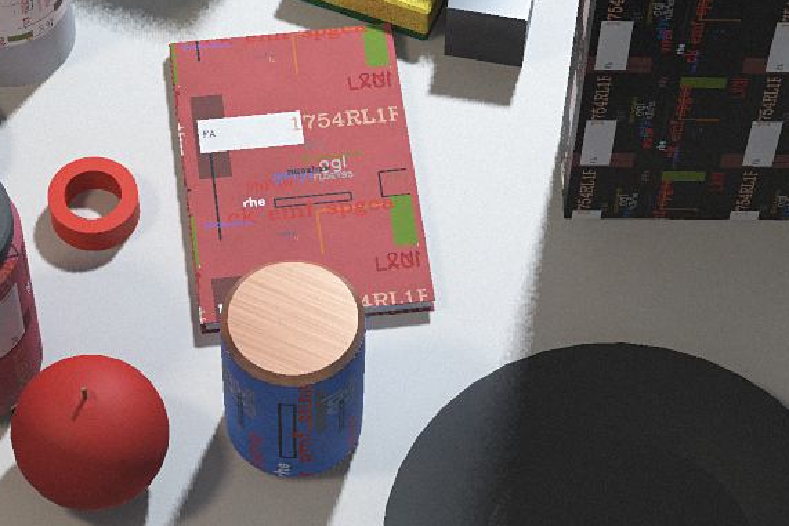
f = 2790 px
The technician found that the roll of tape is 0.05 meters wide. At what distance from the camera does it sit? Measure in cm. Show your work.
Physical size ≈ 5.0 cm (as stated)
Edges: (49, 204), (138, 204)
Size in the image = 138 - 49 = 89 px
Distance from the camera = focal length × physical size / size in the image = 2790 × 5.0 / 89 = 156.7 cm
